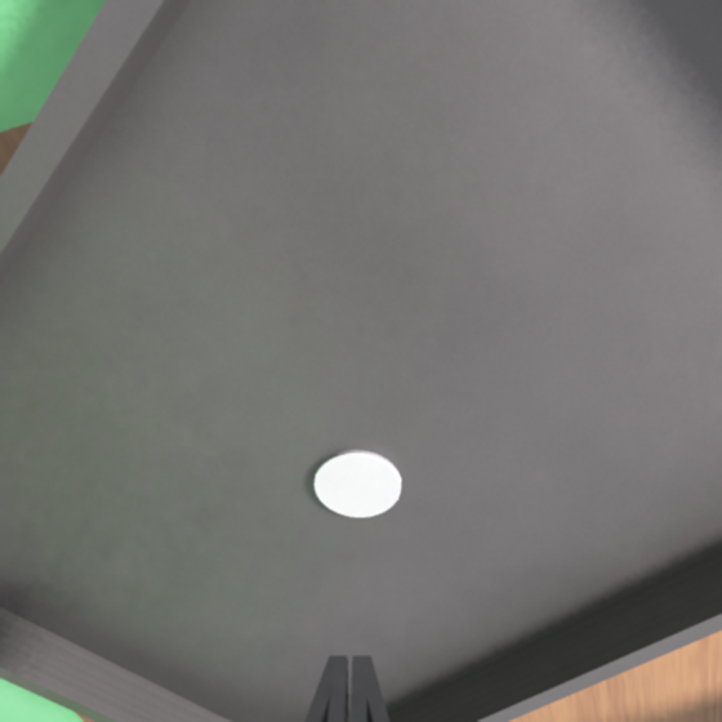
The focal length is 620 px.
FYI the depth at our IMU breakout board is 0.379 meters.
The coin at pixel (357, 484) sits 0.179 meters from the camera.
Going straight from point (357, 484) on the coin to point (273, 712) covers 0.138 meters.
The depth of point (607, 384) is 0.158 meters.
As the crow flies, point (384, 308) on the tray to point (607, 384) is 0.06 meters.
